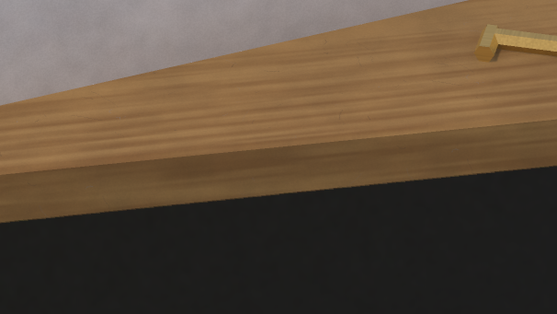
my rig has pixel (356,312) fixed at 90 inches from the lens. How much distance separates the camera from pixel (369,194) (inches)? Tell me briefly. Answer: 87.1 inches from the camera.
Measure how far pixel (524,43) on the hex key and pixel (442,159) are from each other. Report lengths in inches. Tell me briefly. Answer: It comes to 3.4 inches.
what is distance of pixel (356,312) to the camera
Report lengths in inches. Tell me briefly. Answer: The stated value is 90 inches.
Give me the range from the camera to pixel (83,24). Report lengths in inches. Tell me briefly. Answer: 50.1 inches.
